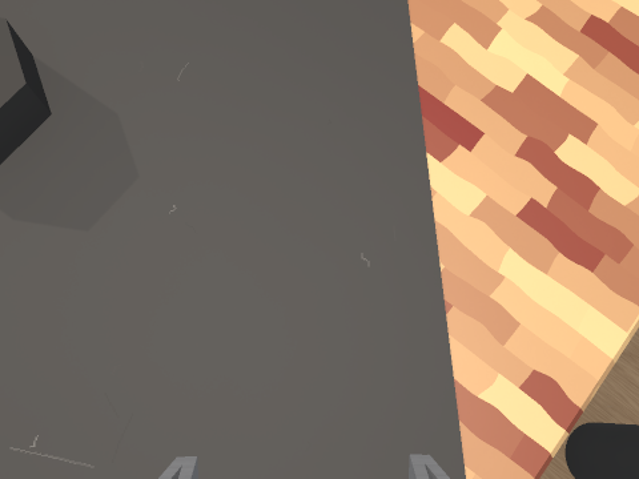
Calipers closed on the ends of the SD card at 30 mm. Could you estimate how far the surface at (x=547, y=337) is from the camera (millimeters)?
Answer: About 190 mm
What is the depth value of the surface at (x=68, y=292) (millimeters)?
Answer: About 187 mm
